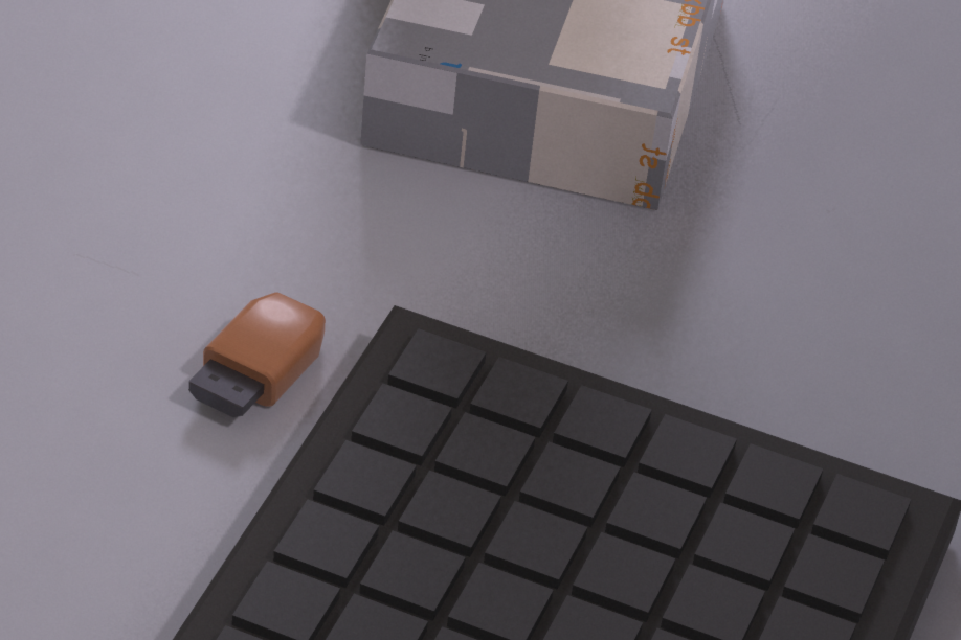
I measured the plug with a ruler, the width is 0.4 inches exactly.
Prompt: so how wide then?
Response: 0.4 inches.

